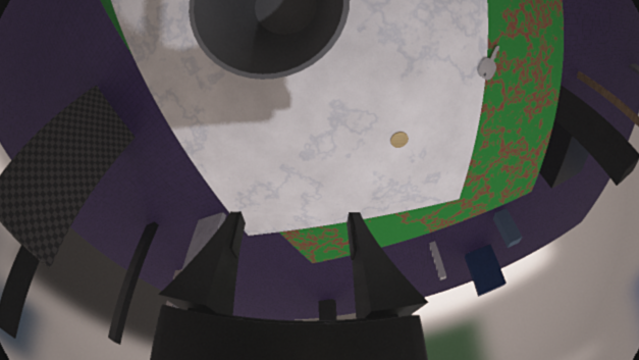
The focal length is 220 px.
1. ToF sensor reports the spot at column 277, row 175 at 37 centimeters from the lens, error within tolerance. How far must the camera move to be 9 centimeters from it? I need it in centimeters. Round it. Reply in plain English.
It works out to 28 centimeters.
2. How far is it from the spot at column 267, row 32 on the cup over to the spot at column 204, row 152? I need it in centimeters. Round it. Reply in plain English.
I get 22 centimeters.
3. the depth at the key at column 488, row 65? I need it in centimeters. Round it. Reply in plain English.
That's 22 centimeters.
